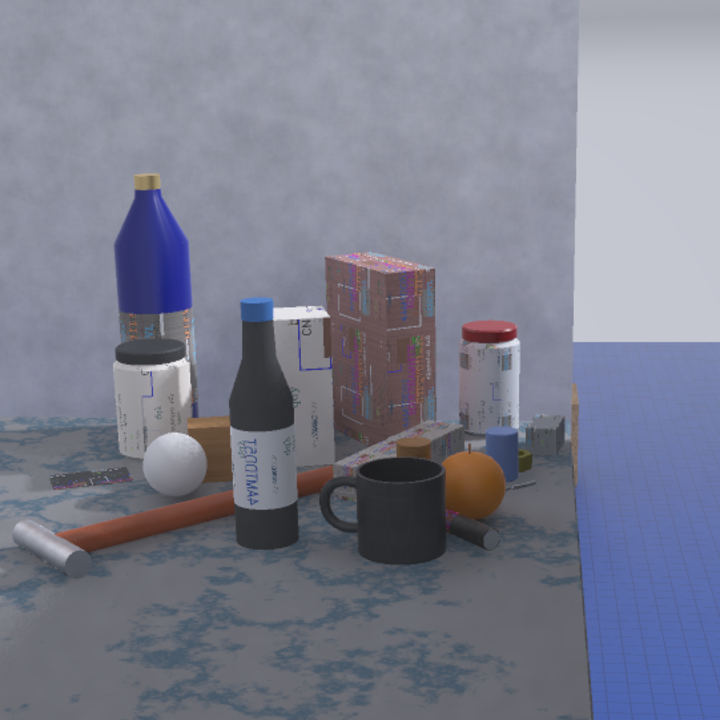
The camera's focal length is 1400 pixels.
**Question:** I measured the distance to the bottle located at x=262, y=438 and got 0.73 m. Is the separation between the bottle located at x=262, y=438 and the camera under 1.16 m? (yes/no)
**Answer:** Yes

